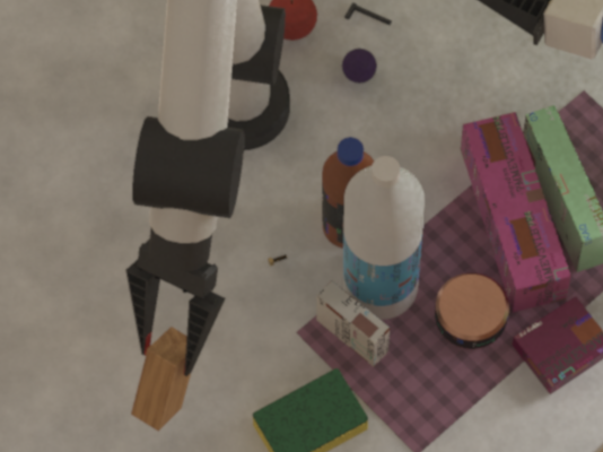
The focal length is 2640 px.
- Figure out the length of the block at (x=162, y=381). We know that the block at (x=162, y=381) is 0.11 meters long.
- 0.11 meters.
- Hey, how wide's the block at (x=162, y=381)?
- Approx. 0.05 meters.
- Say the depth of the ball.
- Approx. 3.13 meters.
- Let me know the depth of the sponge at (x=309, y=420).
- Approx. 2.93 meters.
